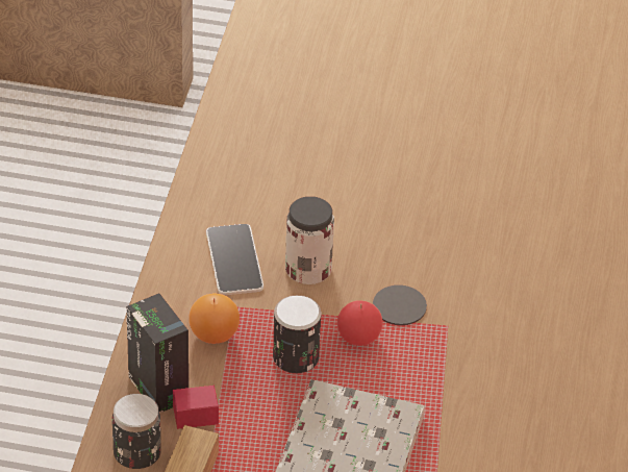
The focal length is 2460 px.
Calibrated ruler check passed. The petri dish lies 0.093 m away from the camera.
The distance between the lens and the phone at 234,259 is 4.1 m.
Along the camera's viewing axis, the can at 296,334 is 3.8 m out.
